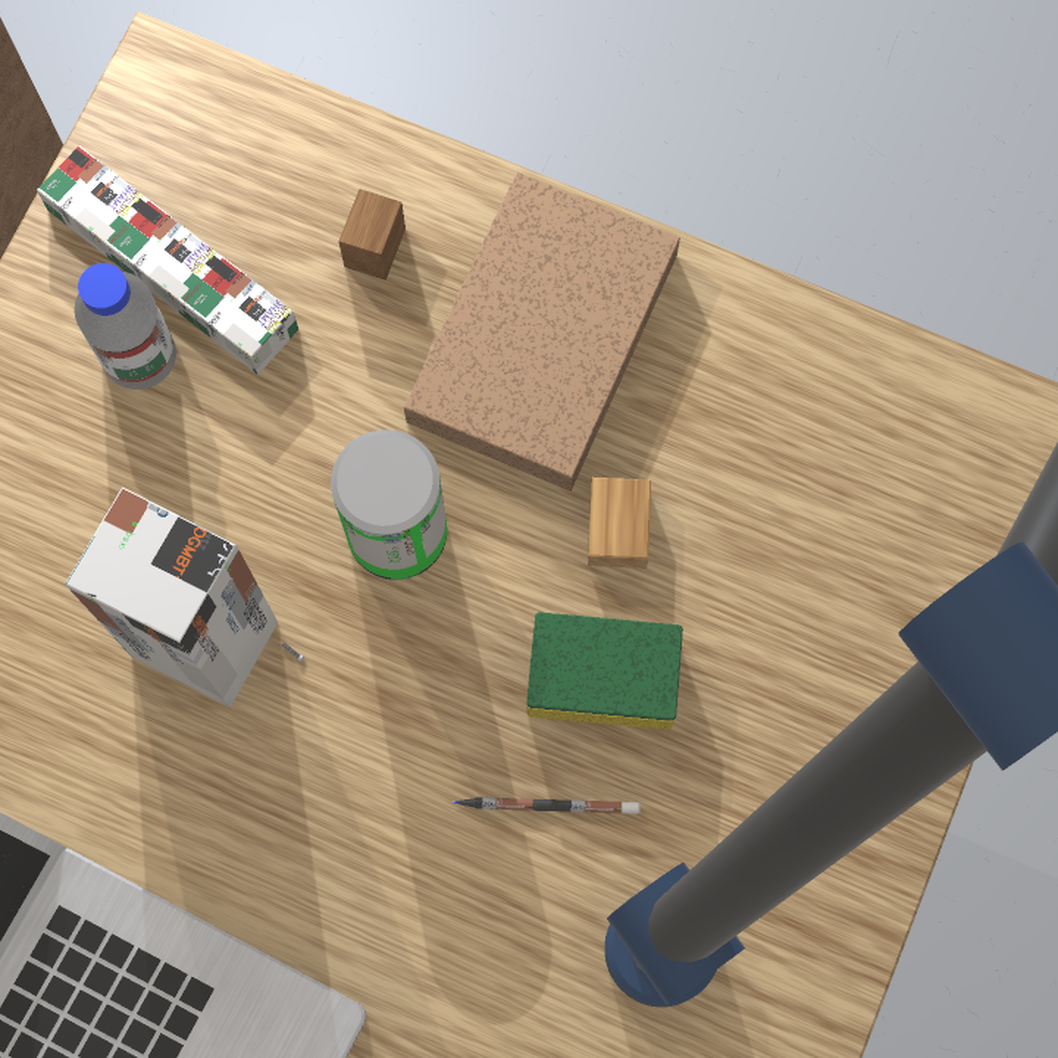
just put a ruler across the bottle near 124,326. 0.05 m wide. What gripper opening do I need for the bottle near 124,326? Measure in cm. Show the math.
True span = 5.0 cm (given)
There's nothing to calculate: the width is 5.0 cm.
